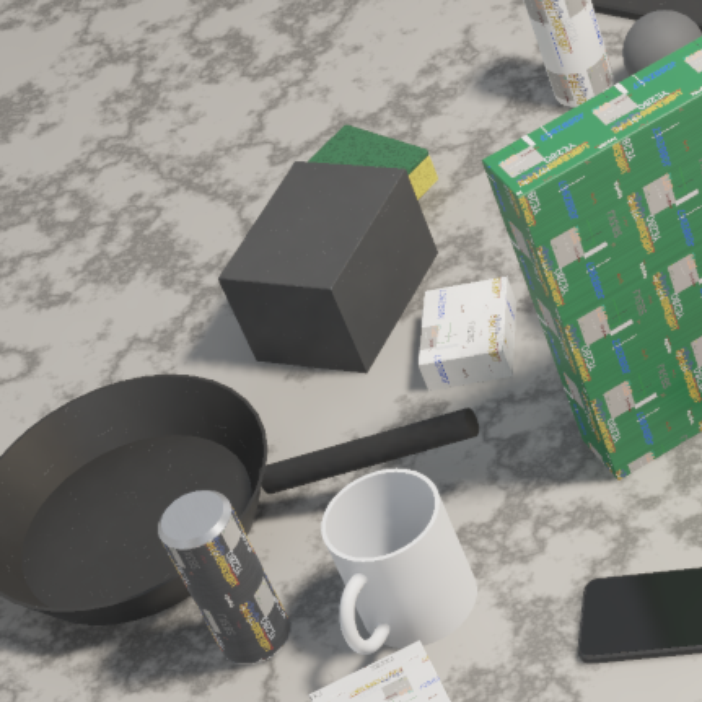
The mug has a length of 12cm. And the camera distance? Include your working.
True span: about 12.0 cm (as stated)
Edges: (381, 472), (415, 641)
Apparent span = sqrt((415 - 381)^2 + (641 - 472)^2) = 172 px
Focal length: about 2560 px
Distance = focal length * true span / apparent span = 2560 * 12.0 / 172 = 178.6 cm
